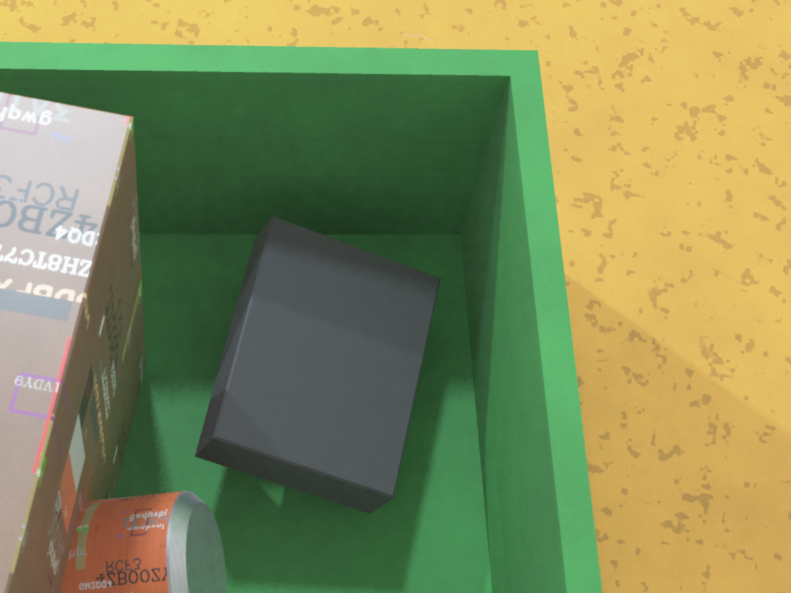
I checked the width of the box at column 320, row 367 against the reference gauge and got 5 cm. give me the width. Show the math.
Actual size ≈ 5.0 cm (given)
Answer: 5.0 cm
